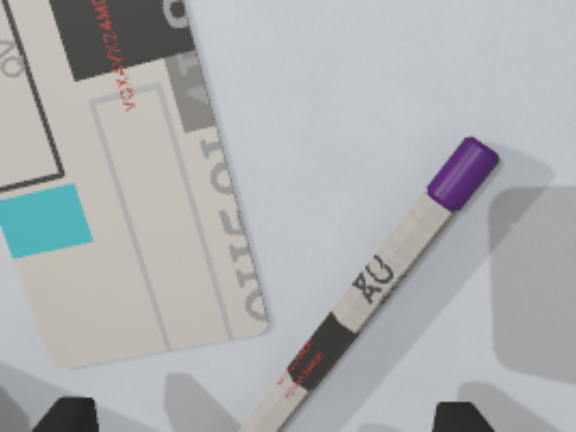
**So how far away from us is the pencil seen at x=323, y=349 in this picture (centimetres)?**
13.3 cm

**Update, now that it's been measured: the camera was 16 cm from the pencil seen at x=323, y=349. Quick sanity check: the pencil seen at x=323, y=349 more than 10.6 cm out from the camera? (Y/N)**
Y

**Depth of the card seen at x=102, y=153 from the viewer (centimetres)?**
16 cm

